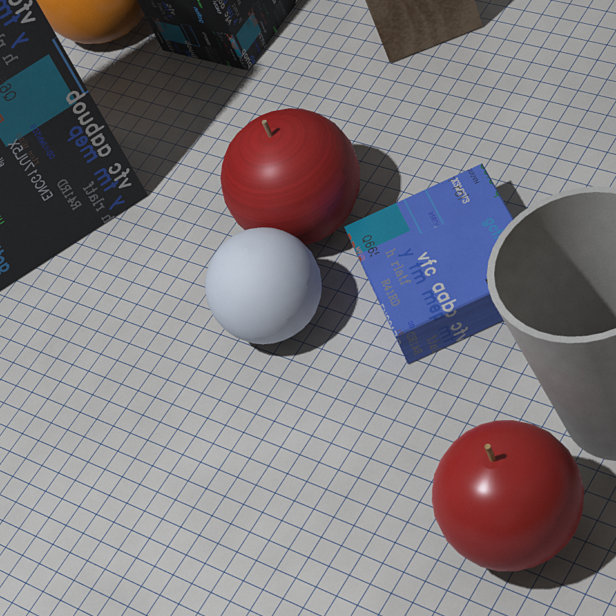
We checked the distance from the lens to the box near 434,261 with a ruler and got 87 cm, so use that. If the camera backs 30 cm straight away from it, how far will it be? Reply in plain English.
It works out to 117 cm.
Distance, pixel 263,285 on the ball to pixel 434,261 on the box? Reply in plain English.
I get 8.8 cm.
